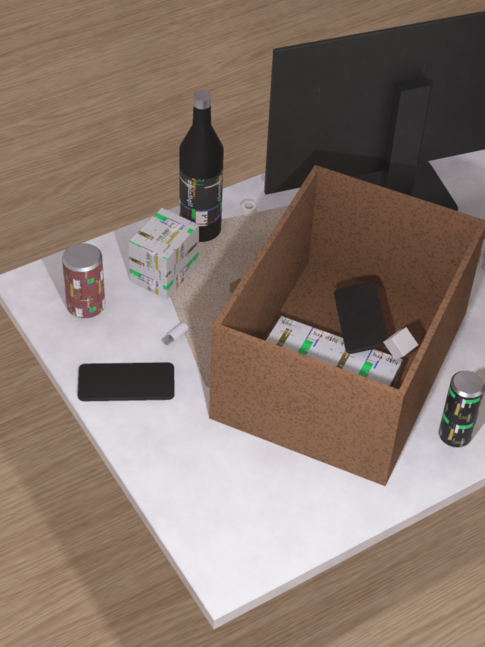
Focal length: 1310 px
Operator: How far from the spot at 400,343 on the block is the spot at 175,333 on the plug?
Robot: 0.39 m or so.
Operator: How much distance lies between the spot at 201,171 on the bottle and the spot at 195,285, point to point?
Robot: Around 0.2 m.
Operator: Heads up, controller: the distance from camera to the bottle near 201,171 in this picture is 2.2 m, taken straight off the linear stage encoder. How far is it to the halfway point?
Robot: It works out to 1.1 m.
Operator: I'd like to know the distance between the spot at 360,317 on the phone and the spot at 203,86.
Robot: 1.66 m
